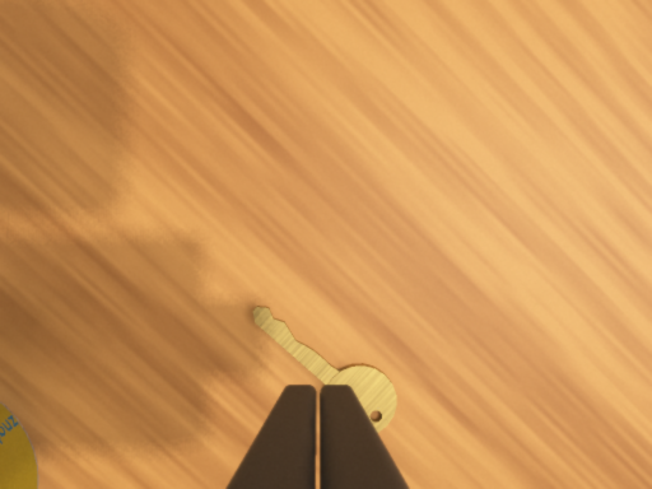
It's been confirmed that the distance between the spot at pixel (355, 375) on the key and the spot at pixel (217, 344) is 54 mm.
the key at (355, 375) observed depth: 231 mm
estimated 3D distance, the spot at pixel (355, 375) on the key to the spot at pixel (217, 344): 54 mm
